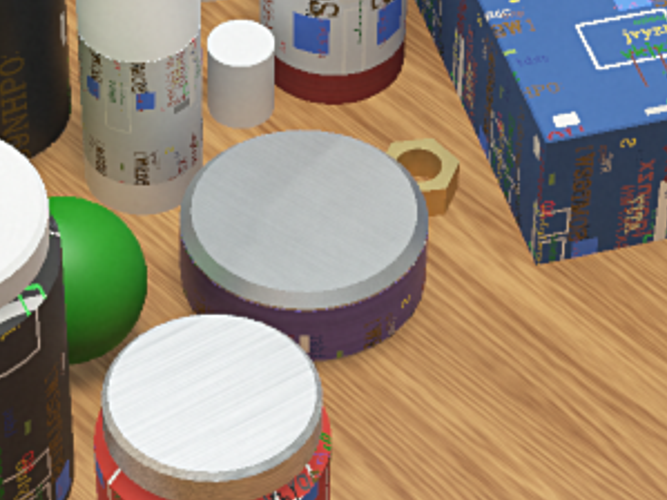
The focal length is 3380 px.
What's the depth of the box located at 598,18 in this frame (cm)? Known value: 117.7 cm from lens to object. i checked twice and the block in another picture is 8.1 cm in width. 117.7 cm.
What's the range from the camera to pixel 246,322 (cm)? Depth: 100.1 cm.
